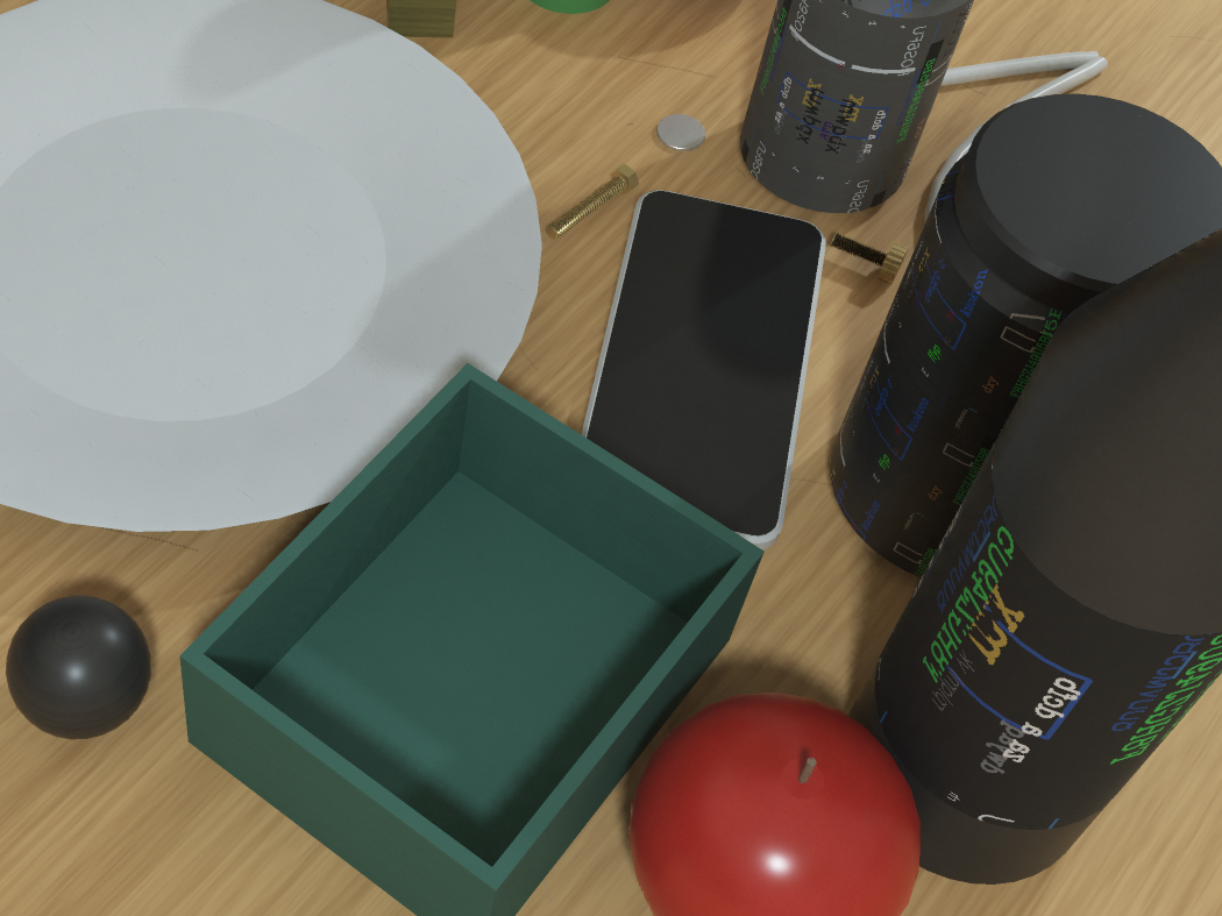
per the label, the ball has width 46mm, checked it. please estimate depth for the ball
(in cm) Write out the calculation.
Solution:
Real size = 4.6 cm (your figure)
Endpoints: (6, 666), (150, 666)
Apparent size = 150 - 6 = 144 px
Focal length ~ 1850 px
Depth = focal length * real size / apparent size = 1850 * 4.6 / 144 = 59.1 cm
